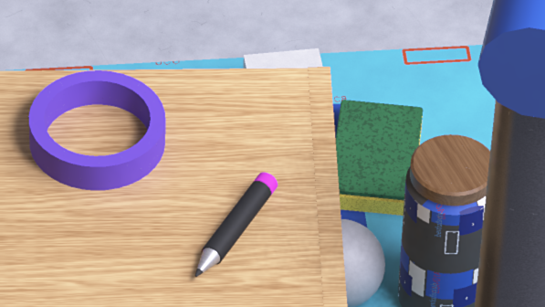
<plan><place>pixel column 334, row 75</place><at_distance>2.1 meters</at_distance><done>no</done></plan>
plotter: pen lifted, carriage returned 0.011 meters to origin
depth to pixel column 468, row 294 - 3.3 meters
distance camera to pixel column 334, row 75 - 3.5 meters
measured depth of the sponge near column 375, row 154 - 3.4 meters
